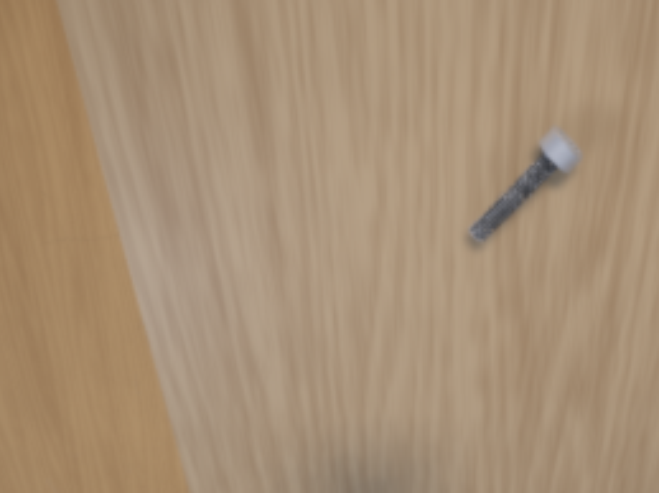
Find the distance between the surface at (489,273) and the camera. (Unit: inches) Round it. 13
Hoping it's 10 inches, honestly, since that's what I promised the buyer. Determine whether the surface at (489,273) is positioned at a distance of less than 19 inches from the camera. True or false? true
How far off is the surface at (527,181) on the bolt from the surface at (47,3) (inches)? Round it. 8
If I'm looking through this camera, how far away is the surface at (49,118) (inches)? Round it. 14
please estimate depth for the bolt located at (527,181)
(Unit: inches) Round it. 12
